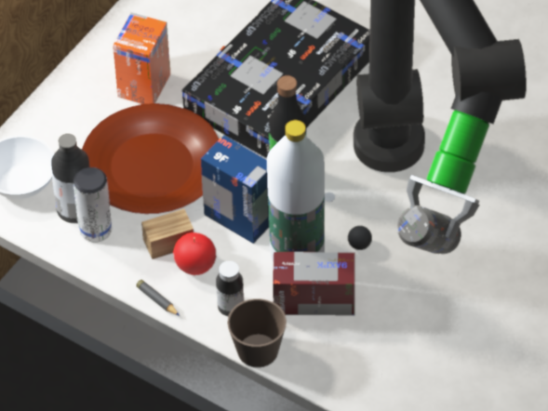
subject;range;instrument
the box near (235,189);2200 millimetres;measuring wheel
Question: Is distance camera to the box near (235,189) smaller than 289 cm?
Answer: Yes

